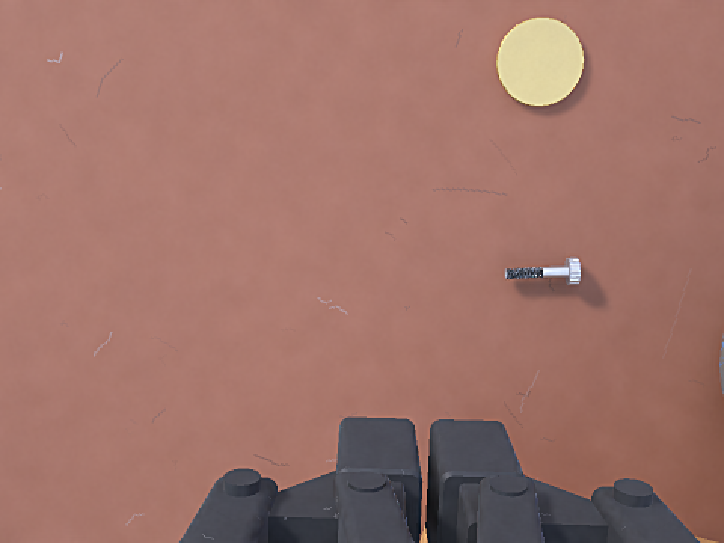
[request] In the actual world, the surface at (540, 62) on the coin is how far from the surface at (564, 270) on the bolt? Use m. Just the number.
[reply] 0.053
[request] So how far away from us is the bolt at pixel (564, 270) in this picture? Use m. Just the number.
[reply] 0.215
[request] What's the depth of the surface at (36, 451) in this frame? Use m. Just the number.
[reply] 0.228
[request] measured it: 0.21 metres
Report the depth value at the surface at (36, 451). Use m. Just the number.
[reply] 0.21
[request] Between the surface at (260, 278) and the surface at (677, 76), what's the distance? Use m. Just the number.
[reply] 0.11
